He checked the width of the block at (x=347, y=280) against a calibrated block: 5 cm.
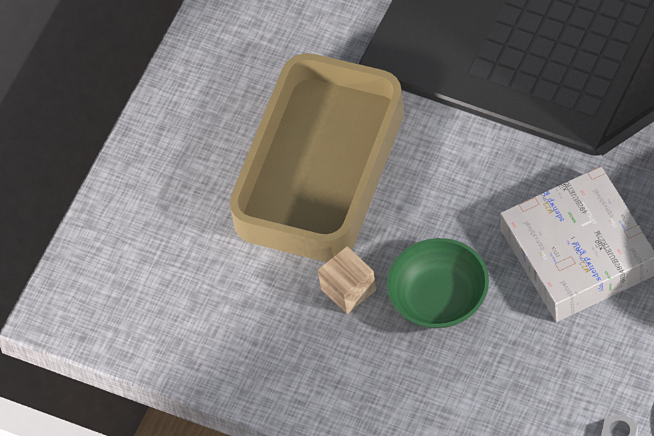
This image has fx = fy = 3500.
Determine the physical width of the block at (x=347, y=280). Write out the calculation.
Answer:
True size ≈ 5.0 cm (from the question)
Answer: 5.0 cm
